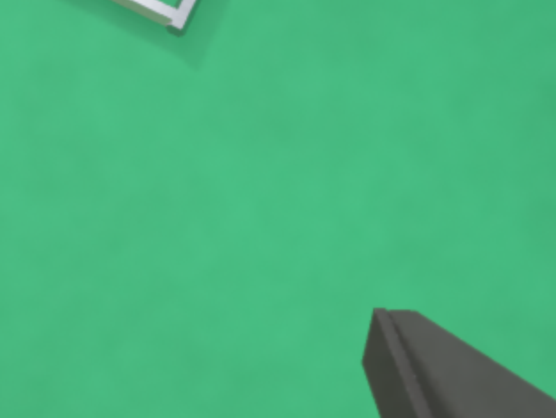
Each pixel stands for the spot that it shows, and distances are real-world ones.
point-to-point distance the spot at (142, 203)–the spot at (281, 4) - 3 inches
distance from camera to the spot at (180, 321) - 8 inches
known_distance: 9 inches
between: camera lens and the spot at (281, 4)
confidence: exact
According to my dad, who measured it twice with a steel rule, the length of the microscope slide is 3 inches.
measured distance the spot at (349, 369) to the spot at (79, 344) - 3 inches
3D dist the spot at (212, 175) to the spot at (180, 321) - 2 inches
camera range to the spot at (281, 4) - 9 inches
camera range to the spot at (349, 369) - 8 inches
